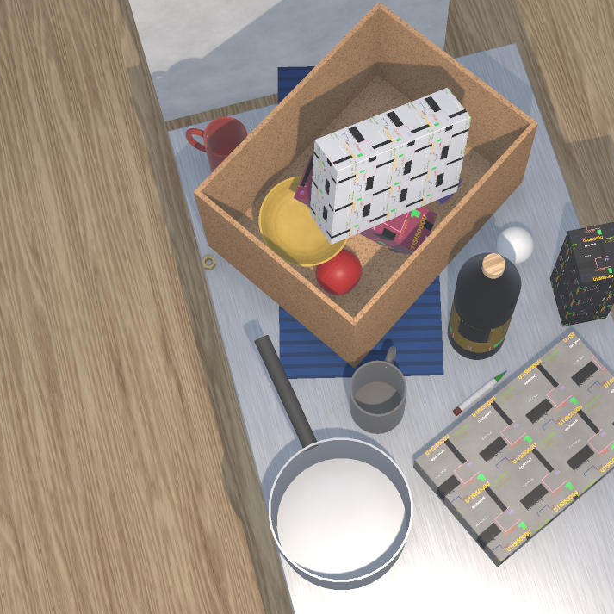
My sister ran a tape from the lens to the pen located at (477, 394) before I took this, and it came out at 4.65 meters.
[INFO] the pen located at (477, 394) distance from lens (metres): 4.65
